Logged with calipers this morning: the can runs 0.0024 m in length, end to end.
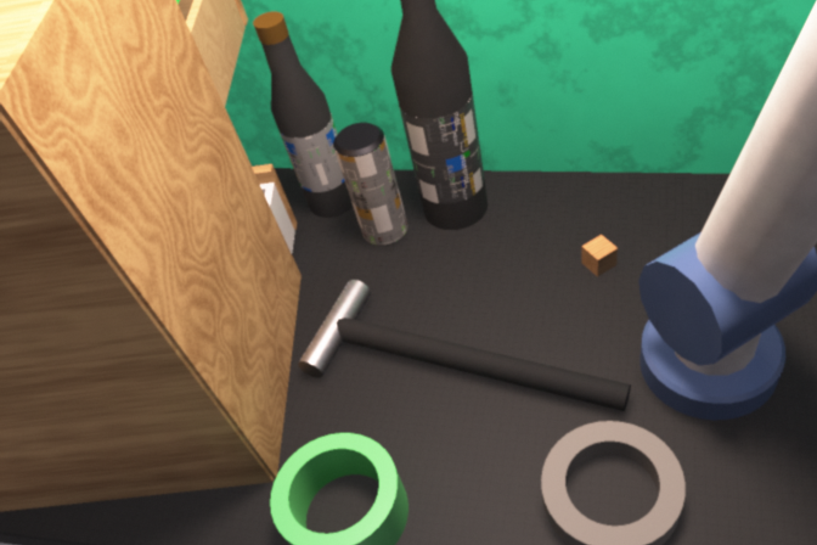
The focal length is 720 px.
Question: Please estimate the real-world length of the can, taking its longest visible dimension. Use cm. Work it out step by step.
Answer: 0.0024 m can't be right, so I'll go by the picture.
Depth ≈ 77.4 cm
Endpoints: (353, 124), (393, 243)
Size in the image = √((393 − 353)² + (243 − 124)²) = 126 px
Real size = depth × size in the image / focal length = 77.4 × 126 / 720 = 13.5 cm
